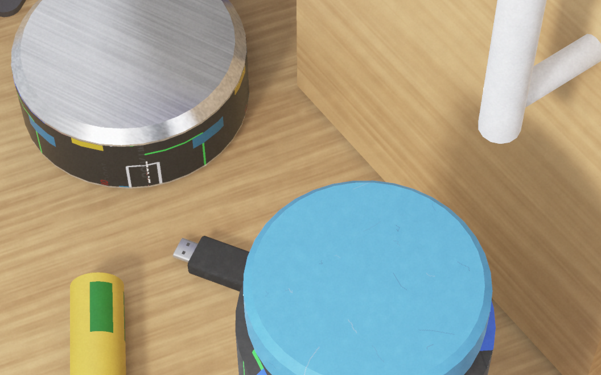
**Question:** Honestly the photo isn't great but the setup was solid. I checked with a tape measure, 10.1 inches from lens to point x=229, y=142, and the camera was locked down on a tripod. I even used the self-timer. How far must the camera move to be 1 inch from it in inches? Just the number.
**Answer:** 9.1

